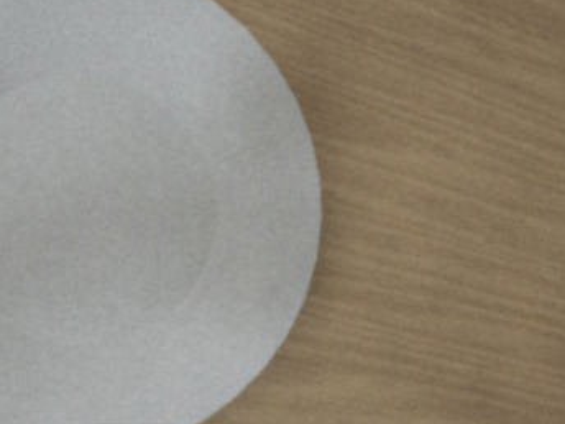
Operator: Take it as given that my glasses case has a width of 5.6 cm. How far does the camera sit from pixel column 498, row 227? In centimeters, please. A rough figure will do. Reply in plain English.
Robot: Estimated at 29 cm.
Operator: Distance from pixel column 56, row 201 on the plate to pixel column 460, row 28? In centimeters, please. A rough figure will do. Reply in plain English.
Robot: Straight line: 23 cm.
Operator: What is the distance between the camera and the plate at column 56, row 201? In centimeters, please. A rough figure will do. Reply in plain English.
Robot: I'd say 21 cm.
